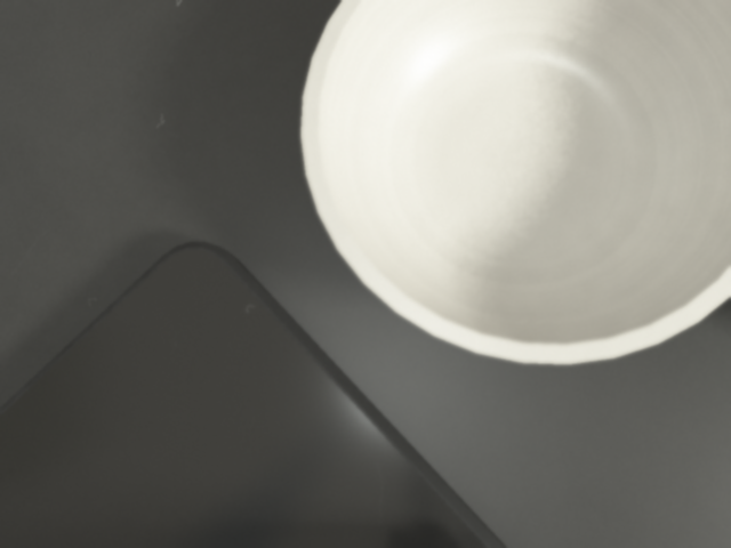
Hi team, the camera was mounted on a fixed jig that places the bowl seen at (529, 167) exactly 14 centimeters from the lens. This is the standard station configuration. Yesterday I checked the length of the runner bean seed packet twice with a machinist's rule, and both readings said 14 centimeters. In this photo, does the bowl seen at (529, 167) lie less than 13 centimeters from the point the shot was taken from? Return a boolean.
False
